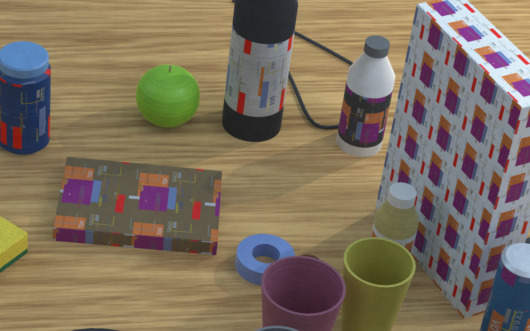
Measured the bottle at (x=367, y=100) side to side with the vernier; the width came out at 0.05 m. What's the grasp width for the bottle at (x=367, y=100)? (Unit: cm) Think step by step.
Real size ≈ 5.0 cm, as given
Answer: 5.0 cm
